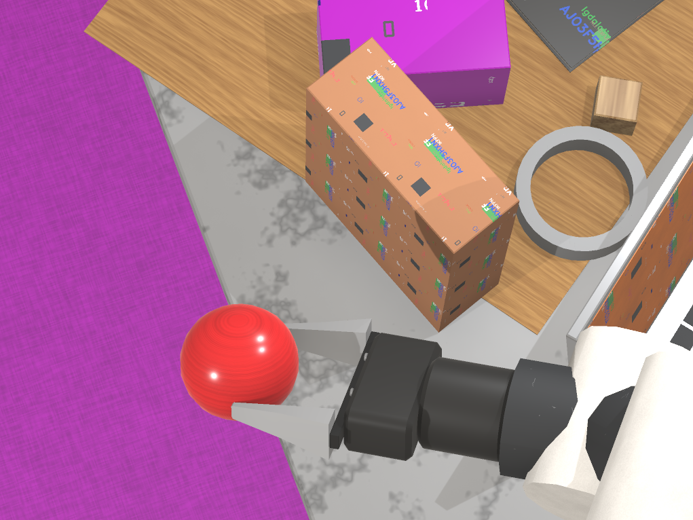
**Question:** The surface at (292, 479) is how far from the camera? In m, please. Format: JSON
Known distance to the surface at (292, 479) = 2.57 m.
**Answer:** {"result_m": 2.57}

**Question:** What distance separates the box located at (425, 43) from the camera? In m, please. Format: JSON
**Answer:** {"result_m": 1.93}

